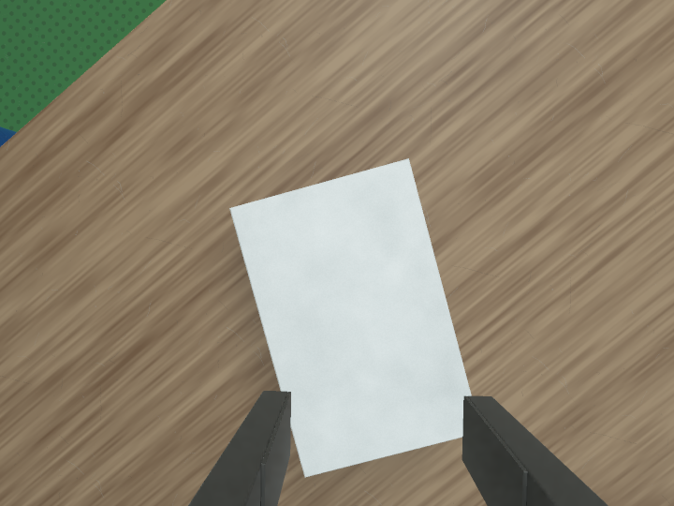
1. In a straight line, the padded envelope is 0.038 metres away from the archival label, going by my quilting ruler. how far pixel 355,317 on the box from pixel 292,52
Approximately 0.184 metres.
